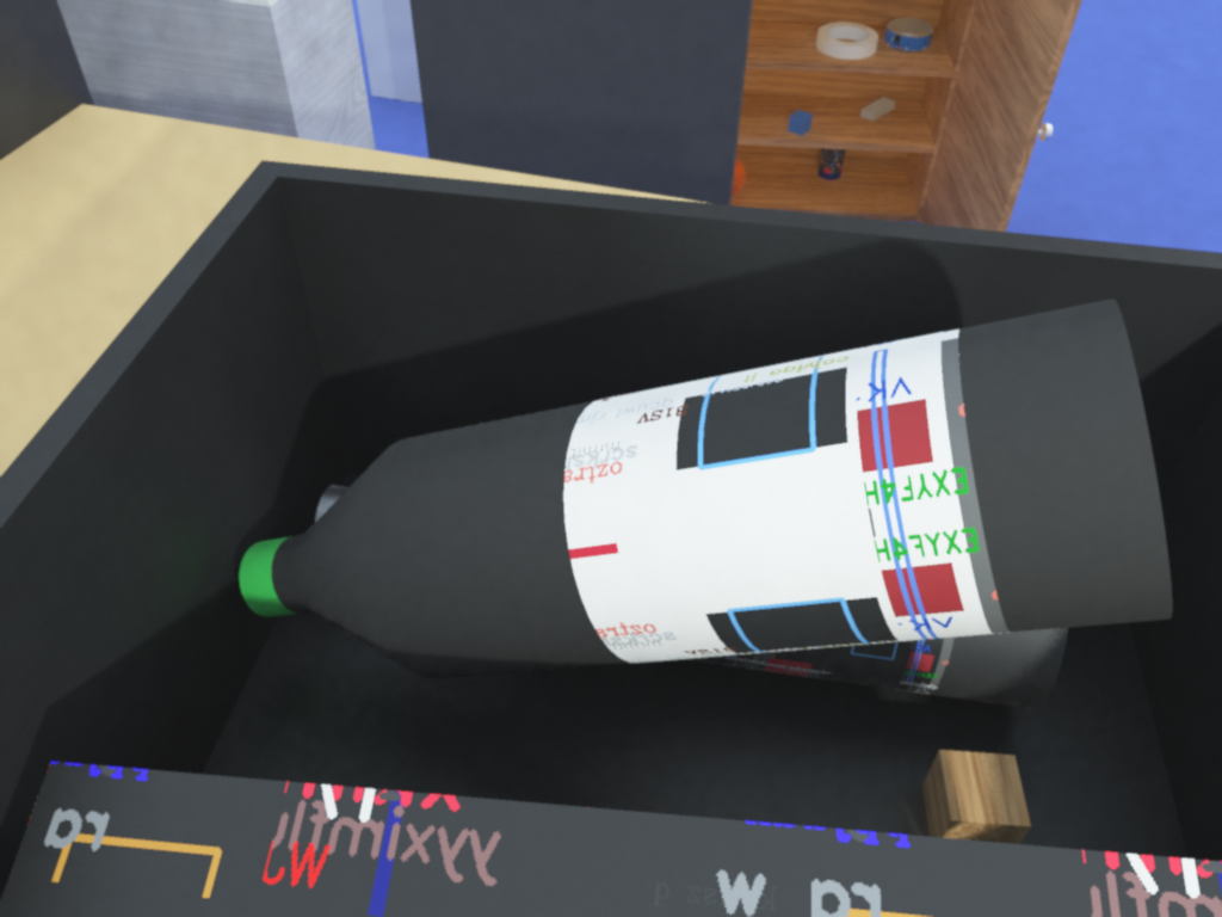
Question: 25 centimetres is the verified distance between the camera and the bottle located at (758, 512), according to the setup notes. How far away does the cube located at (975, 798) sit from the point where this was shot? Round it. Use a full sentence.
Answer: In camera coordinates, the cube located at (975, 798) has a depth of 33 centimetres.

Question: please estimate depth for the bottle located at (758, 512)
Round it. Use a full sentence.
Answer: The z-distance from the camera to the bottle located at (758, 512) is 25 centimetres.

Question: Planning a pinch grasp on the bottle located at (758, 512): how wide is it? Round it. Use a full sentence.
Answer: The width of the bottle located at (758, 512) is 7 centimetres.

